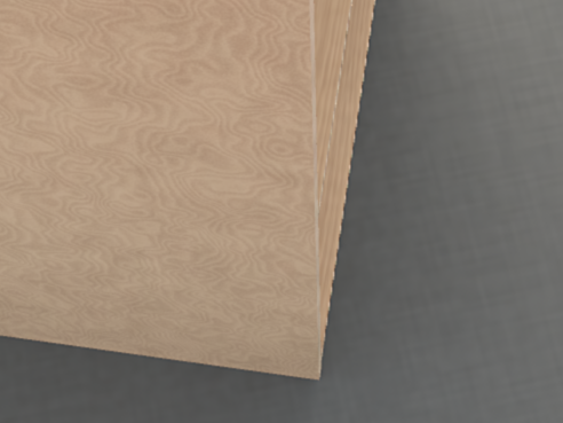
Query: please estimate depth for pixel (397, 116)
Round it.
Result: ~95 cm.
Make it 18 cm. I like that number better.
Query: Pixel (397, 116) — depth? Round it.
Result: ~95 cm.
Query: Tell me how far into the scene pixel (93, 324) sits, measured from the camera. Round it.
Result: ~85 cm.
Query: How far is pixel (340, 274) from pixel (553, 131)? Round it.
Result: ~17 cm.
